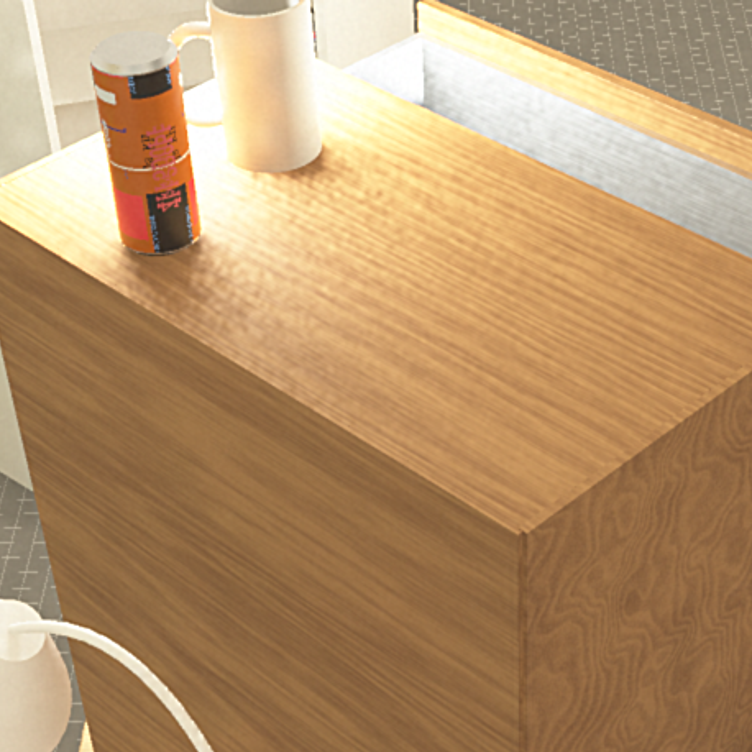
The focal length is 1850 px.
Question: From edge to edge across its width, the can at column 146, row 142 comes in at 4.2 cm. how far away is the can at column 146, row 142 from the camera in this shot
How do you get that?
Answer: Actual span ≈ 4.2 cm (your figure)
Endpoints: (106, 149), (187, 137)
Apparent span = √((187 − 106)² + (149 − 137)²) = 82 px
Distance = focal length × actual span ÷ apparent span = 1850 × 4.2 ÷ 82 = 94.8 cm
